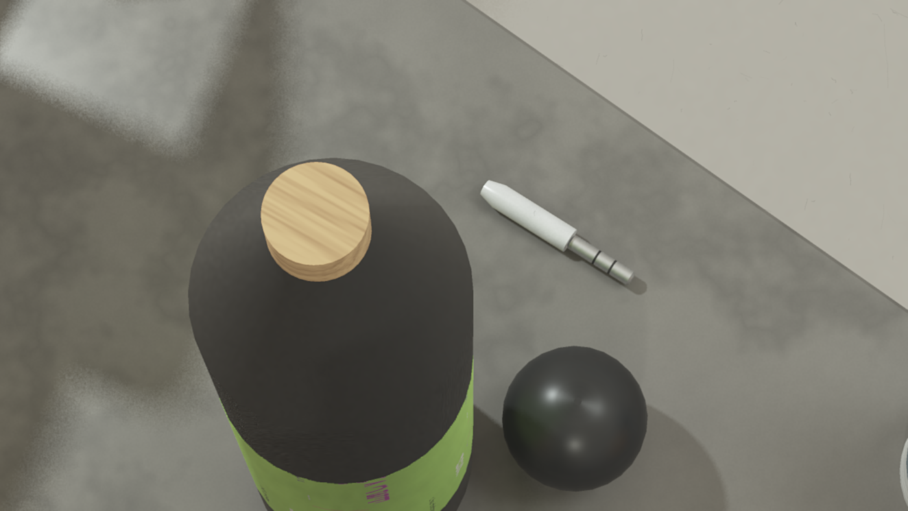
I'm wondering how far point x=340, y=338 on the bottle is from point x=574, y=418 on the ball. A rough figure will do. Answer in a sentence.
I get 9 inches.

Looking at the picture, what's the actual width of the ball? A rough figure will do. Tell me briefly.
roughly 2 inches

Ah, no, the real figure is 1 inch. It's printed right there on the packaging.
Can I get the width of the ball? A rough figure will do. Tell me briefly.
According to the information above, 1 inch.

